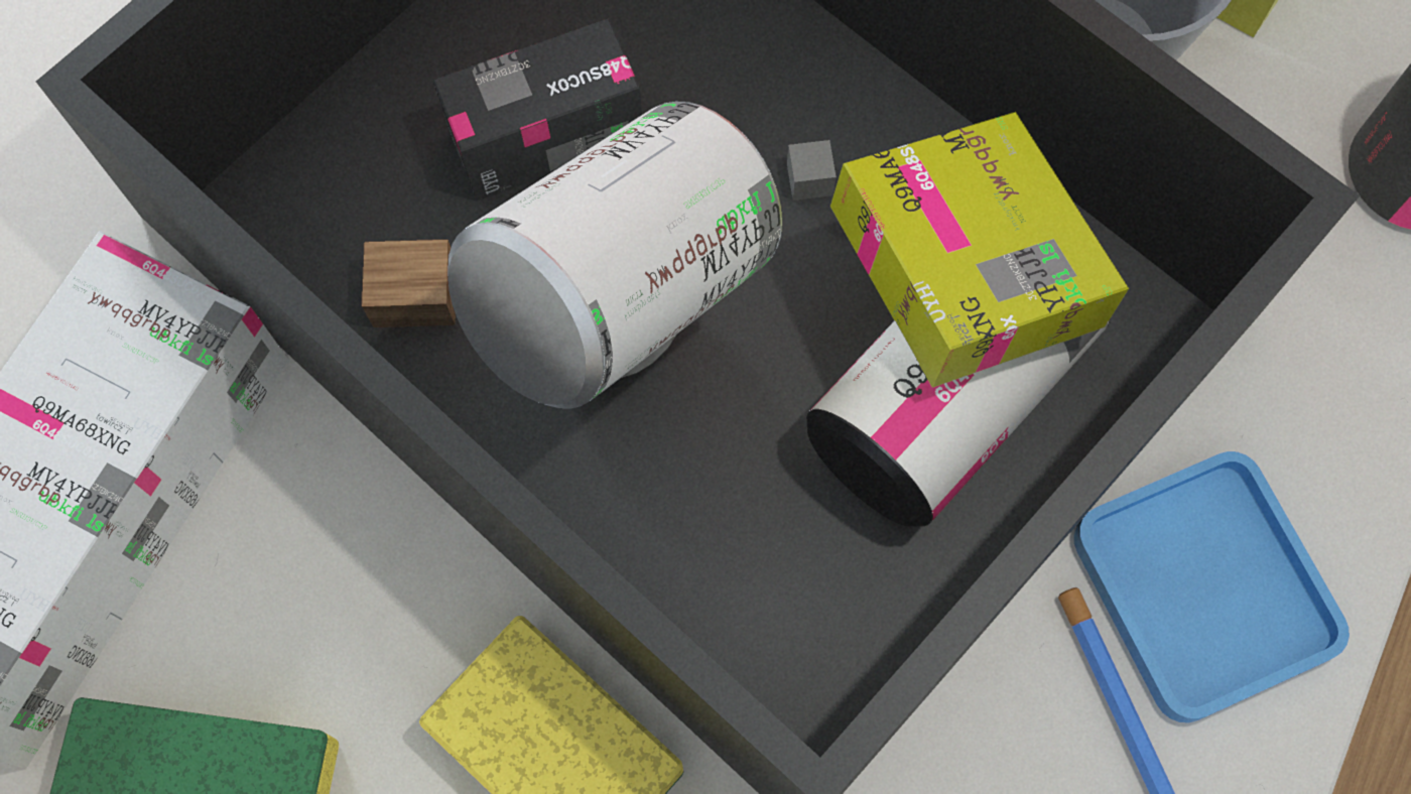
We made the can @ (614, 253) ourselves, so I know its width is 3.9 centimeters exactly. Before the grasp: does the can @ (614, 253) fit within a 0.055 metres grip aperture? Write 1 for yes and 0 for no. 1
